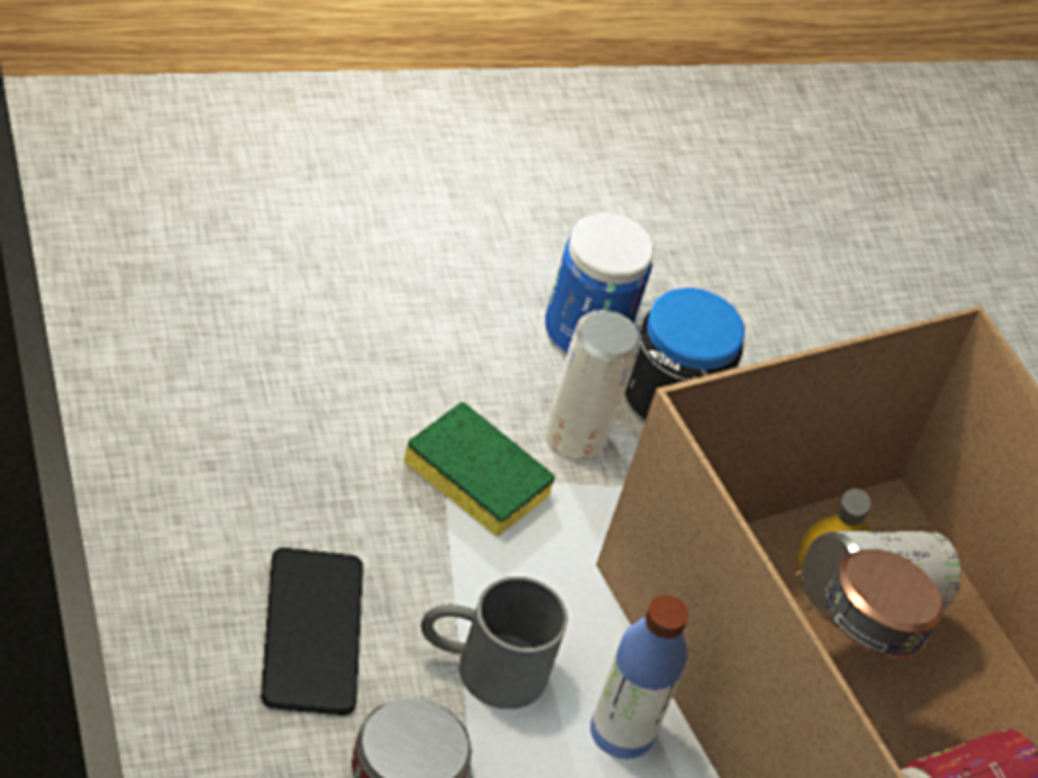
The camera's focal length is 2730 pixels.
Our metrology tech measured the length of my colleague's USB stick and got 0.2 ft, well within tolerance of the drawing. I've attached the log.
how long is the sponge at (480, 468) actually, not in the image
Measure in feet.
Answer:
0.4 ft.
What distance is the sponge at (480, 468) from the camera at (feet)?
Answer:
7.2 ft.
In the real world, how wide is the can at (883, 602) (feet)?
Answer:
0.3 ft.
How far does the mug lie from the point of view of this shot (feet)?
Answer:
6.9 ft.
